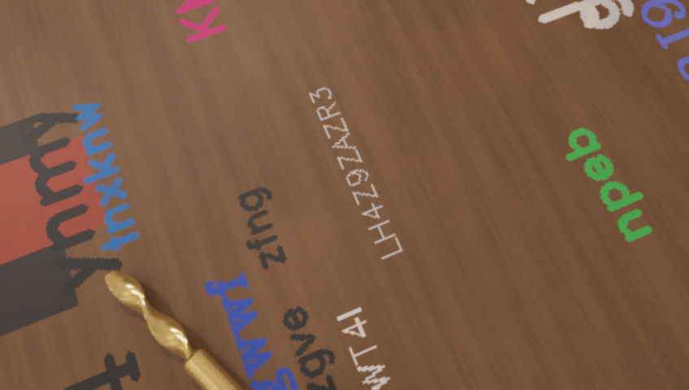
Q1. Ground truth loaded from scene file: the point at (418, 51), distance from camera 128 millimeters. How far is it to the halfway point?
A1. 64 millimeters

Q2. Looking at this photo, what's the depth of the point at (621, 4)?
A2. 132 millimeters

